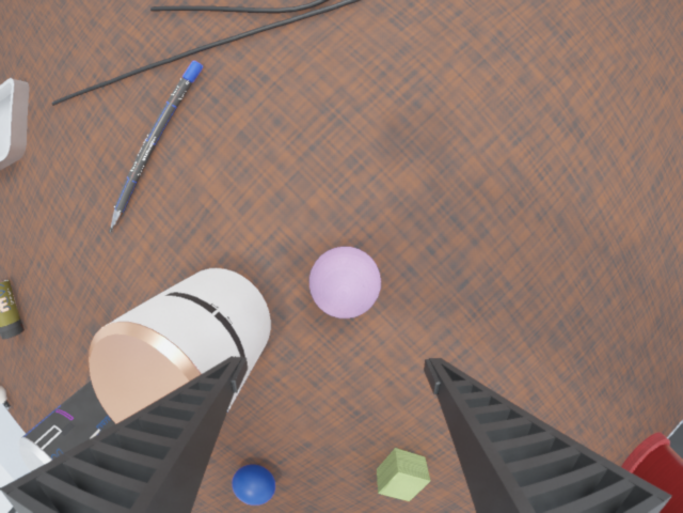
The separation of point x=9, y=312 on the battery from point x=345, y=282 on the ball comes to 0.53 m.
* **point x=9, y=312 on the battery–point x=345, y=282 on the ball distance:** 0.53 m.
